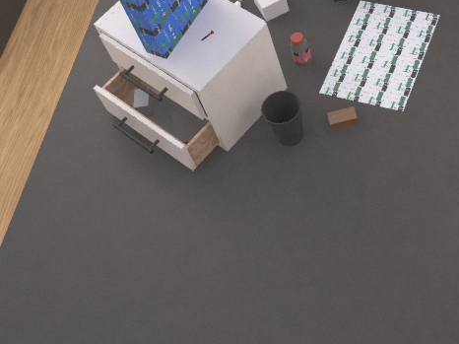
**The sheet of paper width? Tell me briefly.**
The sheet of paper measures 0.7 feet across.

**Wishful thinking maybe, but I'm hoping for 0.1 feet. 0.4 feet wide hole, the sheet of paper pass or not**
No

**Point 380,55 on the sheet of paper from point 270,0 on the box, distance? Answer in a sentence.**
From point 380,55 on the sheet of paper to point 270,0 on the box it is 1.1 feet.

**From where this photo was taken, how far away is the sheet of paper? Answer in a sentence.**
Along the camera's viewing axis, the sheet of paper is 7 feet out.

